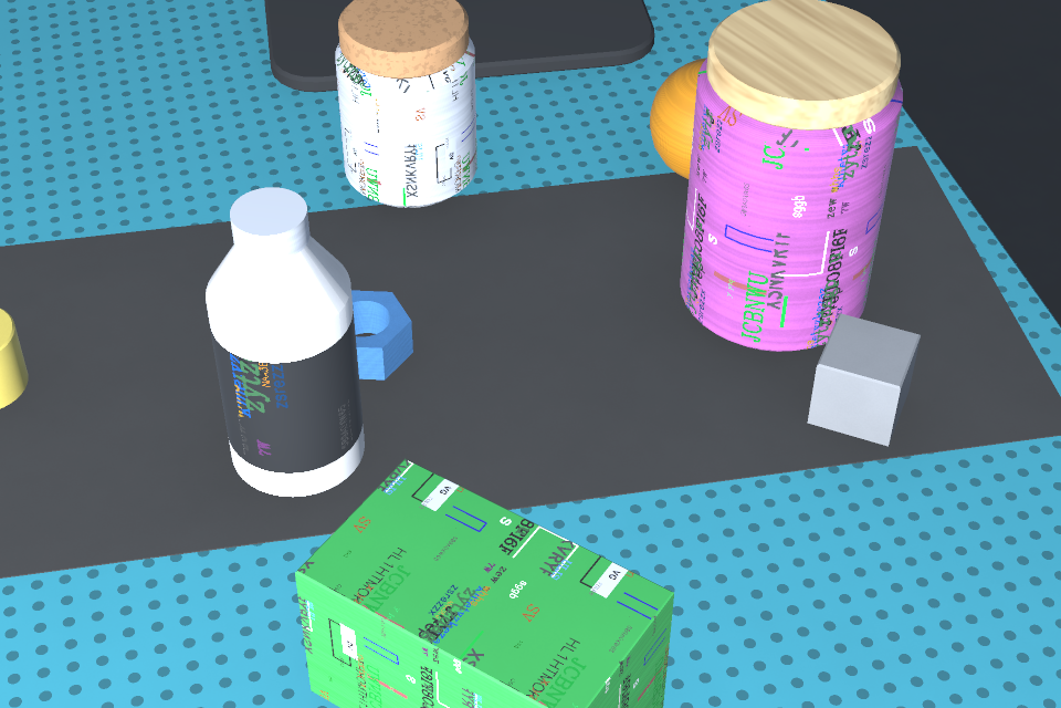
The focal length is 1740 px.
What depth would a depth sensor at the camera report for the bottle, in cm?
Close to 69 cm.

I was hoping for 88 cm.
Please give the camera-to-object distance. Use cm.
It's about 69 cm away.

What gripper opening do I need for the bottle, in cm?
Around 5.7 cm across.

